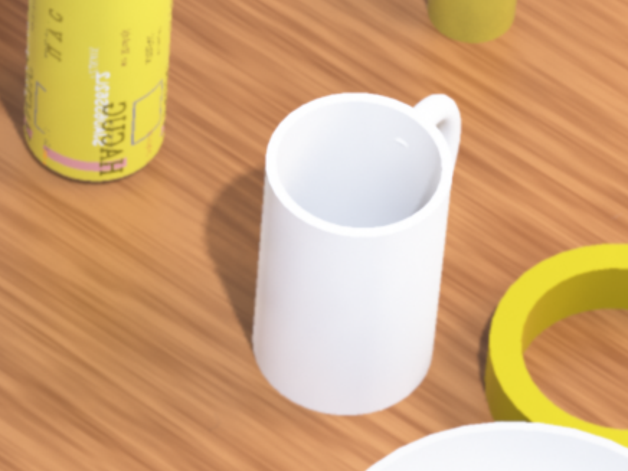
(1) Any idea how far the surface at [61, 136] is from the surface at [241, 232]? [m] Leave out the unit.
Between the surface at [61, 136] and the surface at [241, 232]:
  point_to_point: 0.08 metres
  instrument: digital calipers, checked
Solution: 0.08
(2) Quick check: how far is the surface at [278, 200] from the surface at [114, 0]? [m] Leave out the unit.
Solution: 0.11
